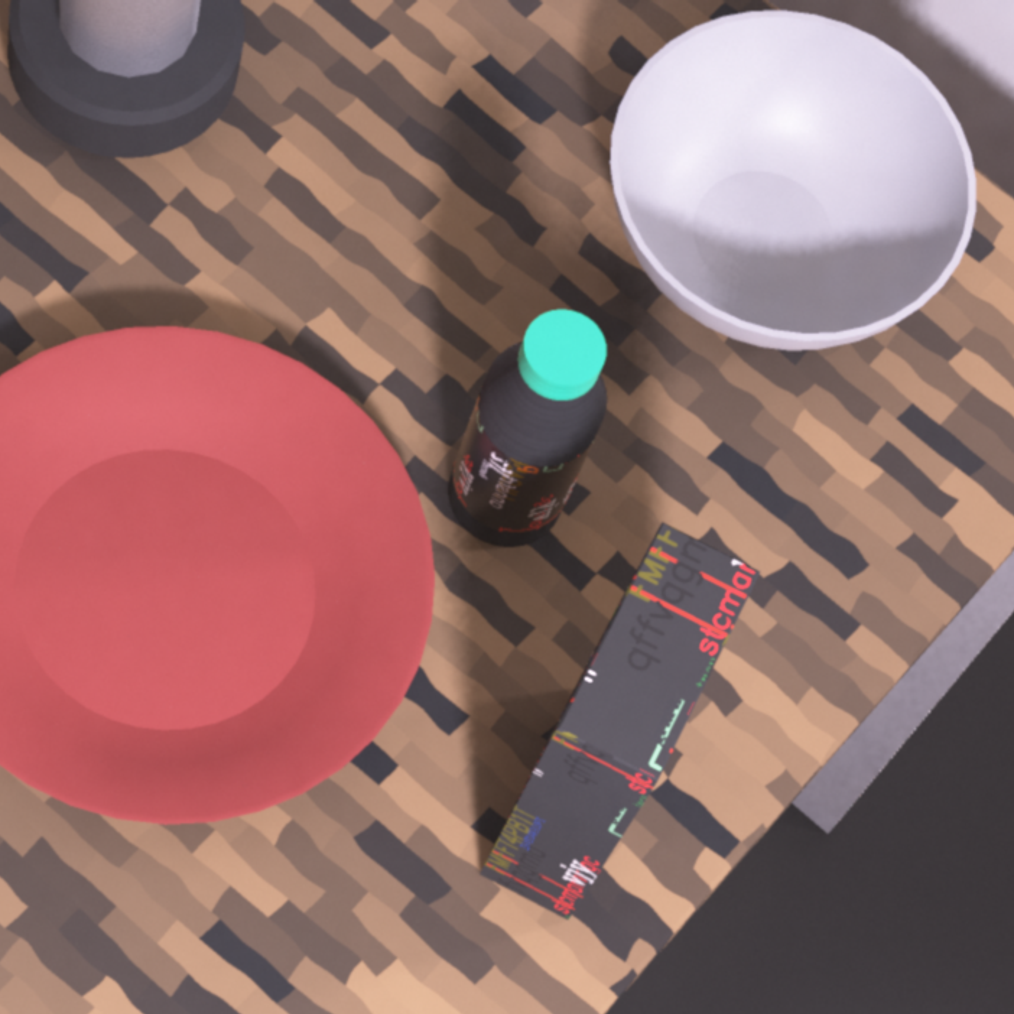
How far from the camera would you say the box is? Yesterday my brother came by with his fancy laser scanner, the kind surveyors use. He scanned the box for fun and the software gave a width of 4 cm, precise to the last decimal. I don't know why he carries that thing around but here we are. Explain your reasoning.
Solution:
Actual span = 4.0 cm (given)
Endpoints: (570, 698), (672, 750)
Apparent span = √((672 − 570)² + (750 − 698)²) = 114 px
Focal length ≈ 3360 px
Distance = focal length × actual span ÷ apparent span = 3360 × 4.0 ÷ 114 = 117.9 cm
